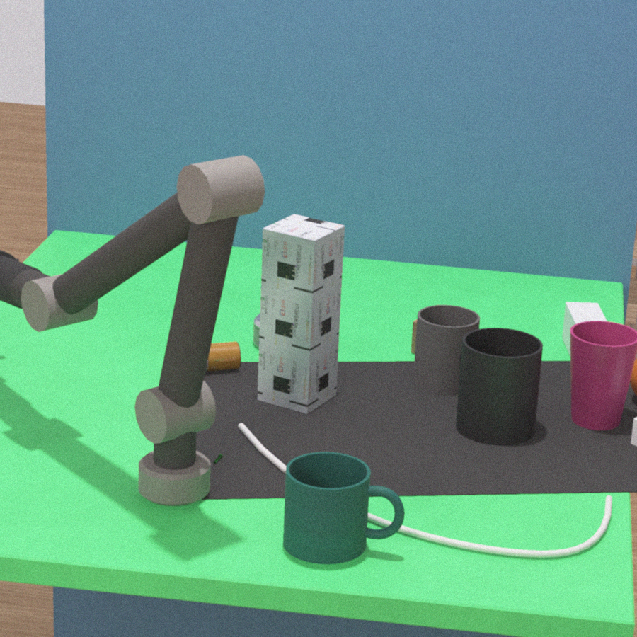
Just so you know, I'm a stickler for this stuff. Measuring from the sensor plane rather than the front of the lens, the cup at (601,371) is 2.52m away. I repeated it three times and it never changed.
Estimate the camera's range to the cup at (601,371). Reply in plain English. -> 2.52m from the camera.
